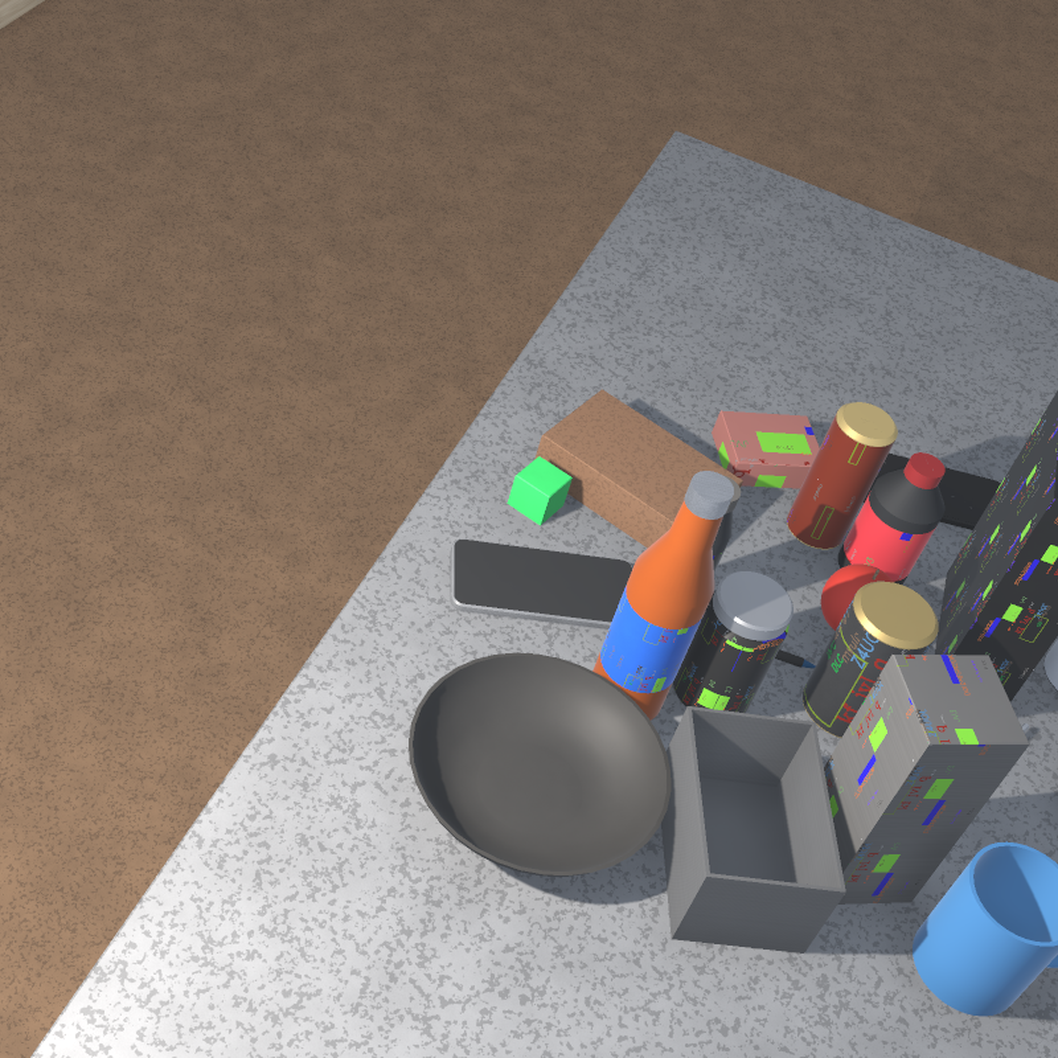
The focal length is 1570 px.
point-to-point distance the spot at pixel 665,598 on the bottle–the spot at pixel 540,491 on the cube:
23.8 centimetres
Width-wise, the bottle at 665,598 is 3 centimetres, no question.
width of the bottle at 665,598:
3 centimetres
